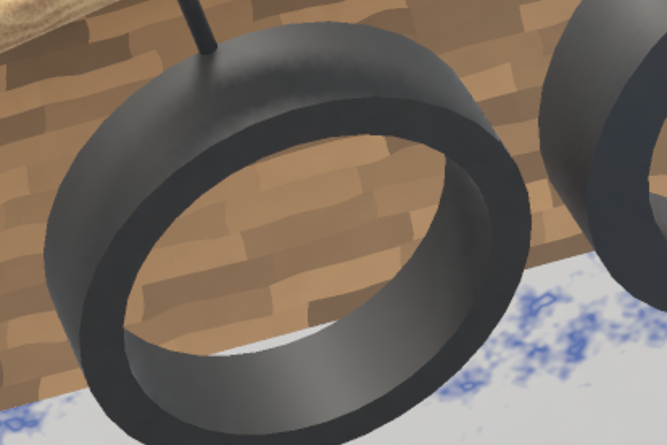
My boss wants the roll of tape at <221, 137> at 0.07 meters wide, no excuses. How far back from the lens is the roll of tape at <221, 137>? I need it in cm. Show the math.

Physical size ~ 8.9 cm
Edges: (76, 354), (493, 129)
Size in the image = sqrt((493 - 76)**2 + (354 - 129)**2) = 474 px
Focal length ~ 2520 px
Depth = focal length * physical size / size in the image = 2520 * 8.9 / 474 = 47.3 cm
